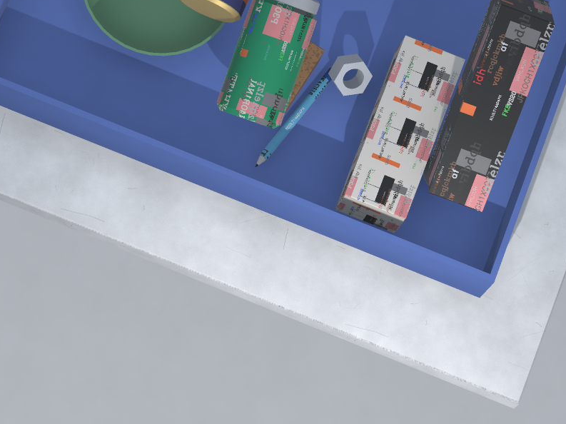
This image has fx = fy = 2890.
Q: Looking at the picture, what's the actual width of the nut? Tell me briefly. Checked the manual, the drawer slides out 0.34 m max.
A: Something like 0.04 m.
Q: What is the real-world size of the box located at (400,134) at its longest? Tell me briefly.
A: 0.2 m, roughly.
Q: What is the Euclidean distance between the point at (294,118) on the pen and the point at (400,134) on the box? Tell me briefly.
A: About 0.12 m, straight-line.
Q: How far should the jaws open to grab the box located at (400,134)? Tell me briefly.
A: Roughly 0.07 m.
